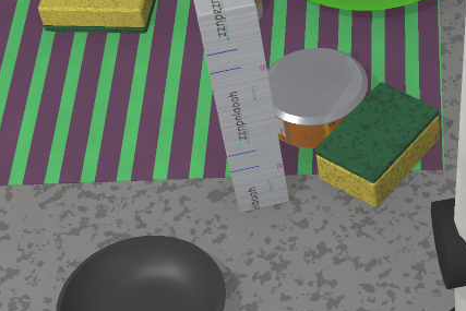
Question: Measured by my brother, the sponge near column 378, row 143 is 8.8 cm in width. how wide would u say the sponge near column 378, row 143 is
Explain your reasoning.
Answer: True size ≈ 8.8 cm (your figure)
Answer: 8.8 cm
